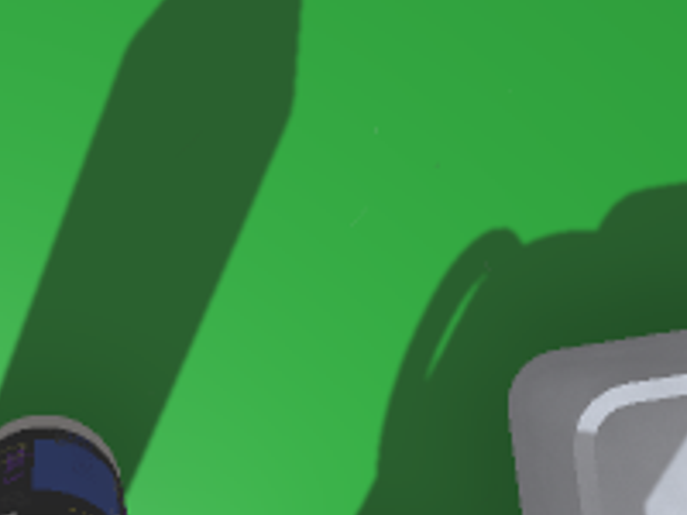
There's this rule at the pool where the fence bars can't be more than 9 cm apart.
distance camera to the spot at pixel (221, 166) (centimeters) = 37
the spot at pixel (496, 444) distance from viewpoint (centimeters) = 40.8
